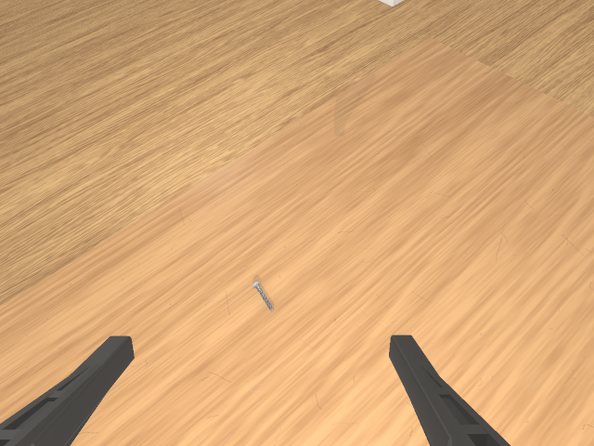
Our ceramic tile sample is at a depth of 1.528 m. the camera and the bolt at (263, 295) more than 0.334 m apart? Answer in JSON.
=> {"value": false}
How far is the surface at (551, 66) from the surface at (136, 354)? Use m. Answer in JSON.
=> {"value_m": 2.389}
